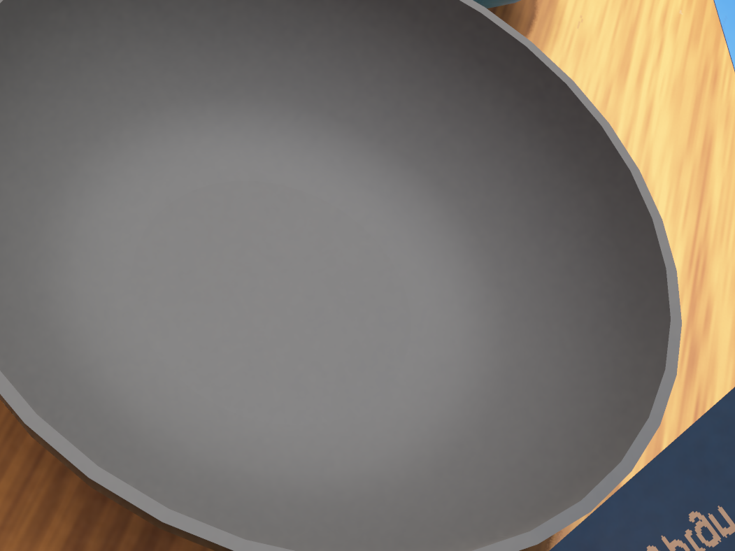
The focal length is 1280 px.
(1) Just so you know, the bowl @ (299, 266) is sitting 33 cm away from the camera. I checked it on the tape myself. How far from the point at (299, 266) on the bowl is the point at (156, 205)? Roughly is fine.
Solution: It comes to 4 cm.
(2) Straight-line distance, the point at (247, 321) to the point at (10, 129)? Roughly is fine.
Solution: 7 cm
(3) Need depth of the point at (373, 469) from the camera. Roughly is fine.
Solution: Depth: 30 cm.
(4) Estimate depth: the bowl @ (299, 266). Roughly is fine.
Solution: From what you told me, 33 cm.
